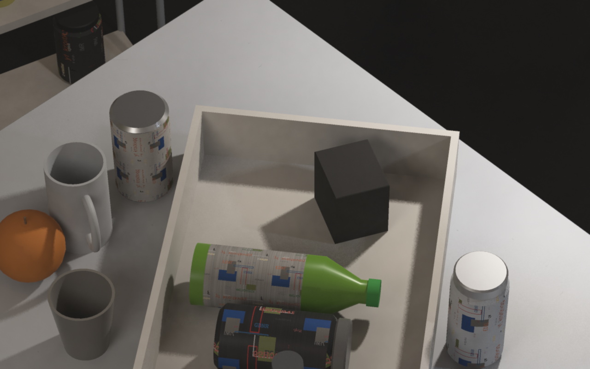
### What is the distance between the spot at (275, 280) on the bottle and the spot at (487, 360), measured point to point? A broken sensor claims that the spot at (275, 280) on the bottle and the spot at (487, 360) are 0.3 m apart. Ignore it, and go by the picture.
0.24 m

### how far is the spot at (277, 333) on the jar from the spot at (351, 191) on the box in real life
0.21 m

